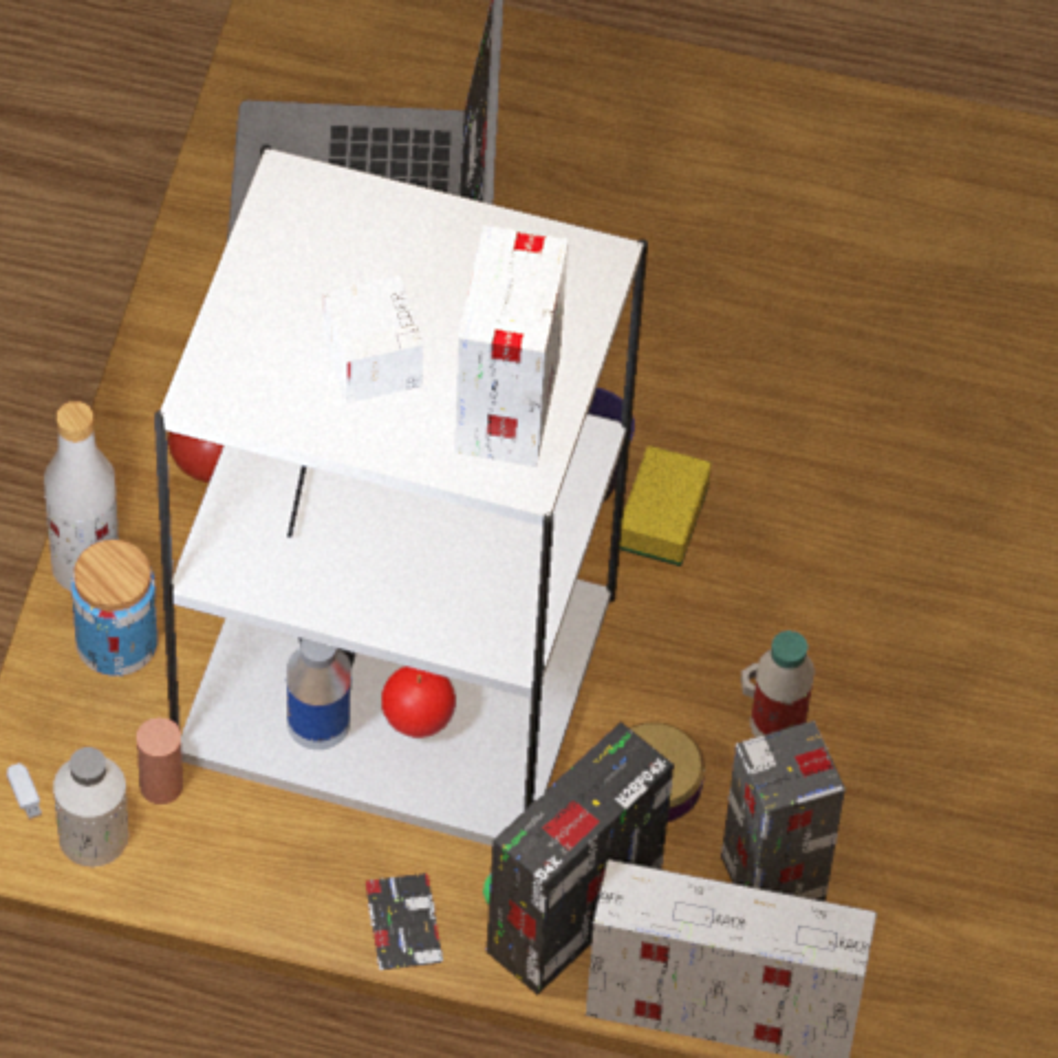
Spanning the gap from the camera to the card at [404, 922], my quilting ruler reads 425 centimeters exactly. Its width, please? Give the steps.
Distance: about 425.0 cm (your figure)
Edges: (372, 926), (435, 916)
Span in the image = sqrt((435 - 372)^2 + (926 - 916)^2) = 64 px
Focal length: about 5070 px
Real span = distance * span in the image / focal length = 425.0 * 64 / 5070 = 5.4 cm
